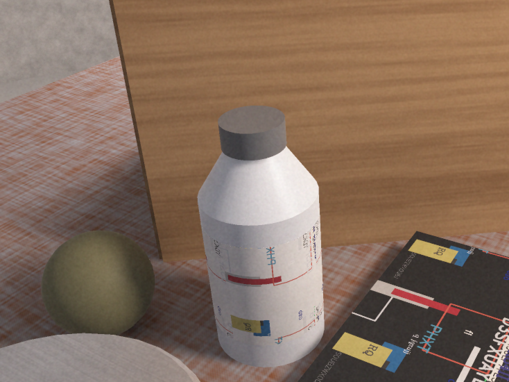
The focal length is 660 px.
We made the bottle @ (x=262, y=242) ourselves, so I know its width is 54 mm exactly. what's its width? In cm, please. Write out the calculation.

True size ≈ 5.4 cm, as given
There's nothing to calculate: the width is 5.4 cm.
